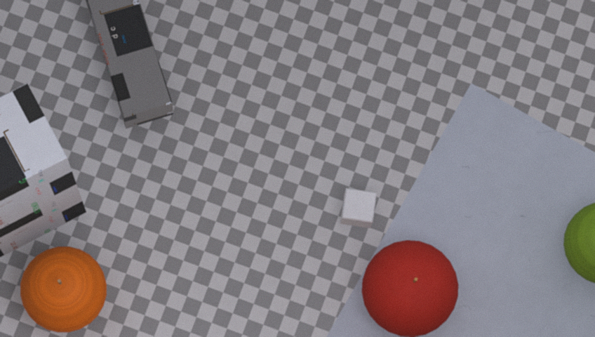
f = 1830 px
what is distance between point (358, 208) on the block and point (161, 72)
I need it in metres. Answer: 0.2 meters
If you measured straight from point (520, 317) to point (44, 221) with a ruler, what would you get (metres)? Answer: 0.39 meters
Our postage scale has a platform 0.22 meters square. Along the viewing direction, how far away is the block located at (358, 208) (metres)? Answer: 1.49 meters
